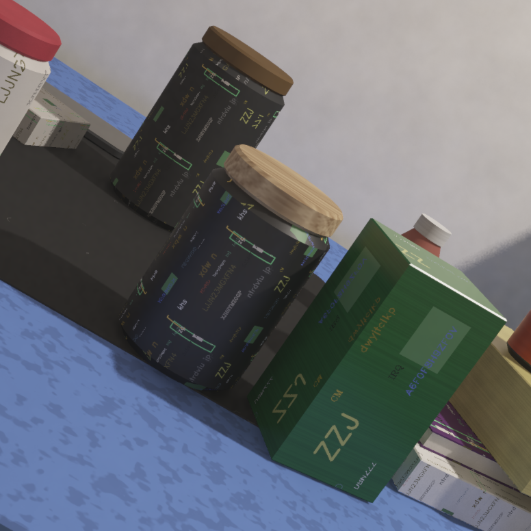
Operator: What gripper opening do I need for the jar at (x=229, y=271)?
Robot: 7.5 cm
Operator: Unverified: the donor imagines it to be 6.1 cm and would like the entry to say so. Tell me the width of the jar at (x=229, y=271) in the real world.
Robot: 7.5 cm
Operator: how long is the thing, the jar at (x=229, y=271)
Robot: 13.3 cm
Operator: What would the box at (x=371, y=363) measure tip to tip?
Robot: 14.1 cm
